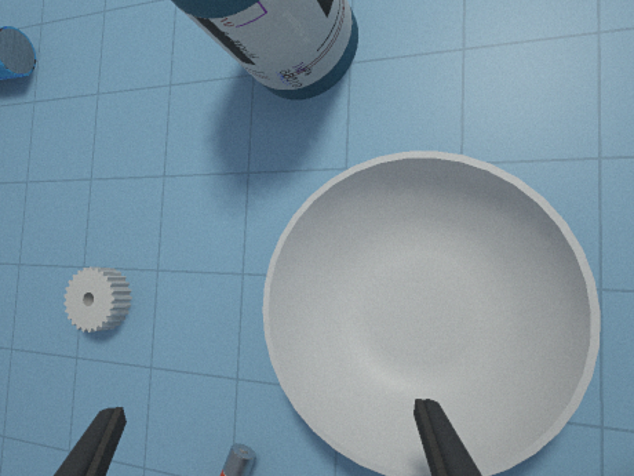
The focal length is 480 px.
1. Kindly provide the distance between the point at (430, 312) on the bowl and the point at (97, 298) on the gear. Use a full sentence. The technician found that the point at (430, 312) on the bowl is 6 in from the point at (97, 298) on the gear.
A string stretched from the point at (430, 312) on the bowl to the point at (97, 298) on the gear would measure 6 in.
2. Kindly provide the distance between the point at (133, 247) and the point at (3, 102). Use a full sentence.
Measured point to point, the point at (133, 247) and the point at (3, 102) are 5 in apart.
